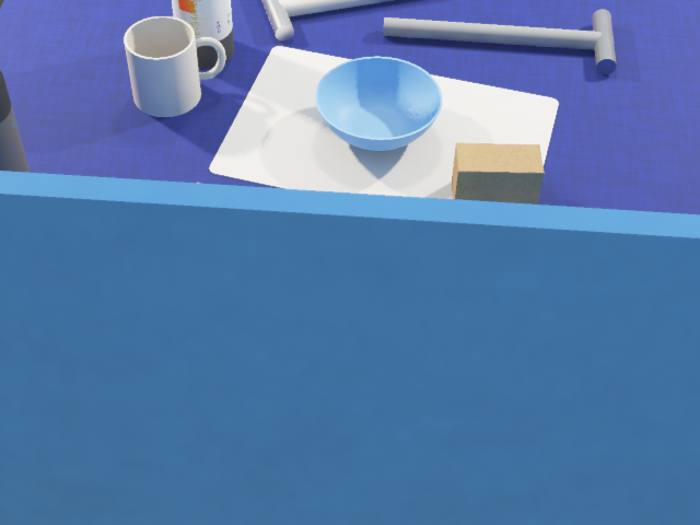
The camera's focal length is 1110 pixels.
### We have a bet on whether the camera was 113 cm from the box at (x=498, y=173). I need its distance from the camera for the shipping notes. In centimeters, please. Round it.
127 cm

